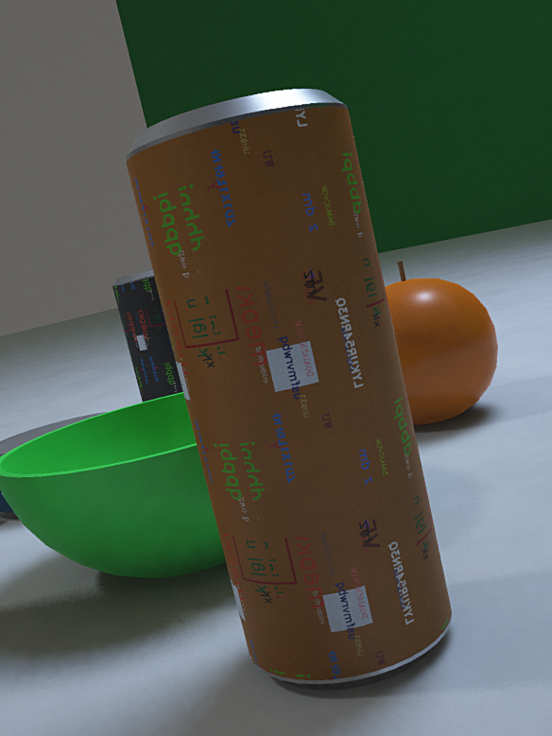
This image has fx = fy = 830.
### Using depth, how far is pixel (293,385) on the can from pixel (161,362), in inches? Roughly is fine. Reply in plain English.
Straight line: 17 inches.

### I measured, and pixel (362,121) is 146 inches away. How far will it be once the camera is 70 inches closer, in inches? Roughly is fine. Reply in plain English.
Going by the figure you gave, it's 76 inches.

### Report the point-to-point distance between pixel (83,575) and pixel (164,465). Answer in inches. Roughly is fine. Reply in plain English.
I get 4 inches.

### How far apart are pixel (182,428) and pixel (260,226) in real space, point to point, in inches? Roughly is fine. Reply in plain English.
8 inches

